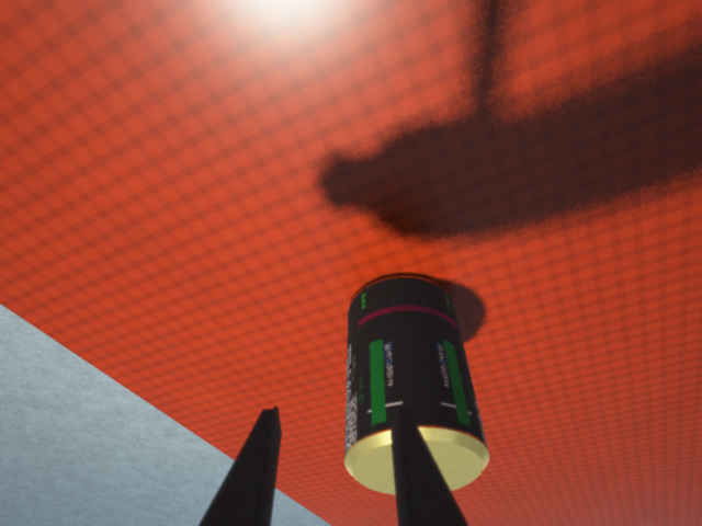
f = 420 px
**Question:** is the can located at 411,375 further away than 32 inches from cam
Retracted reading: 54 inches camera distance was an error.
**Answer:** no

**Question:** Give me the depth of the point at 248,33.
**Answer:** 7.2 inches

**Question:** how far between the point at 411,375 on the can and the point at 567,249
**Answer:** 5.1 inches

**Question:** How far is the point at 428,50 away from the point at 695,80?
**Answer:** 4.9 inches

